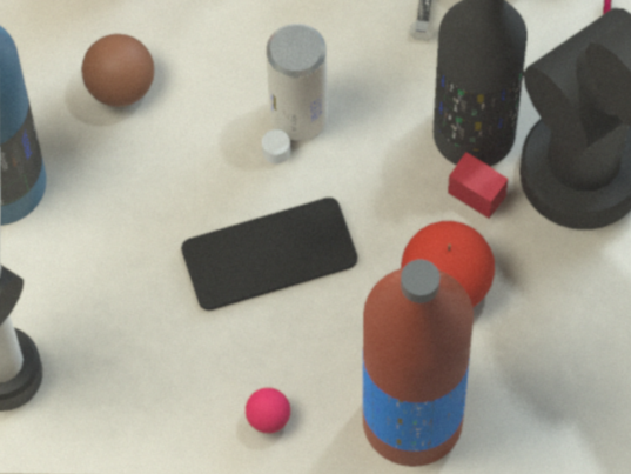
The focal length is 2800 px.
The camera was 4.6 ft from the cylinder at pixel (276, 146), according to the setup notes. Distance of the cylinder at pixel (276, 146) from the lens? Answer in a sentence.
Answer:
Measured from the camera, the cylinder at pixel (276, 146) is 4.6 ft away.
